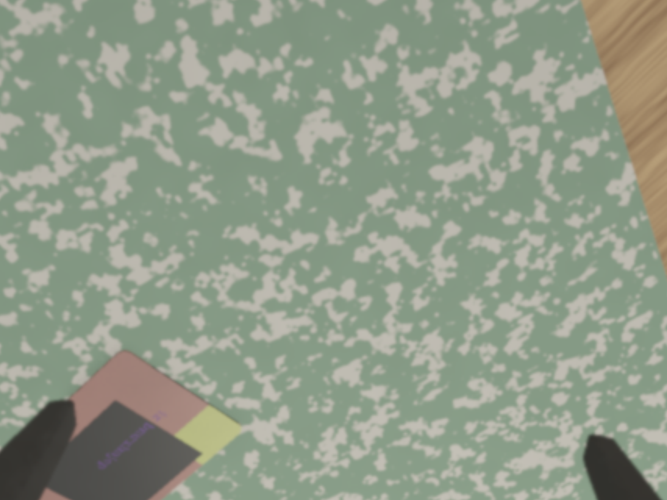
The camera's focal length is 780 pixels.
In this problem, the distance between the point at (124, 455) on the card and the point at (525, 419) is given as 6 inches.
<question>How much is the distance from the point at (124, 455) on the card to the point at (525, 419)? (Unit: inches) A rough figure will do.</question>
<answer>The answer is 6 inches.</answer>
